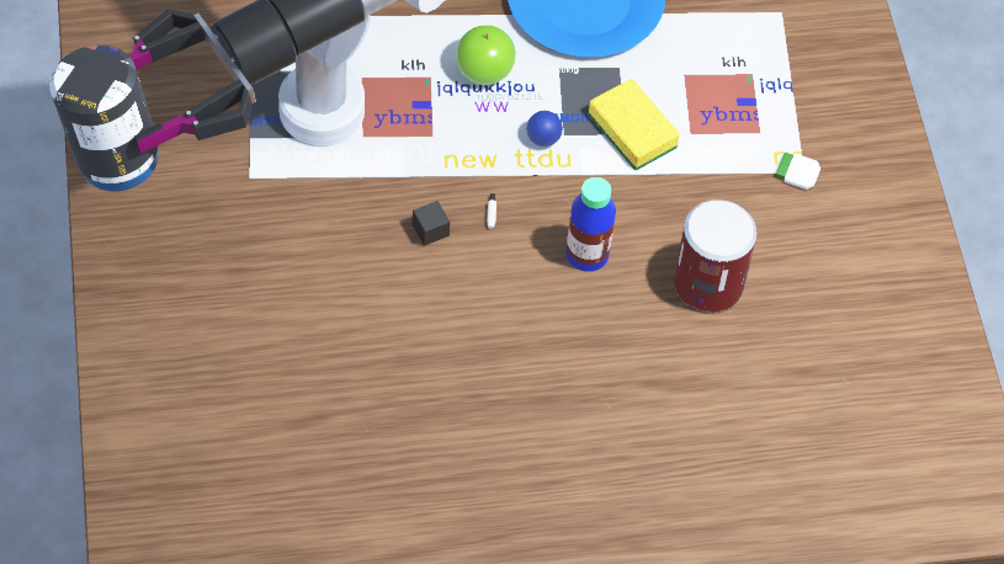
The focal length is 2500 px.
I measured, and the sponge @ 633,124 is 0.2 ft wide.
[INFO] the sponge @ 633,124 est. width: 0.2 ft.
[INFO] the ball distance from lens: 8.5 ft.
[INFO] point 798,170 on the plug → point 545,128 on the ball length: 0.9 ft.
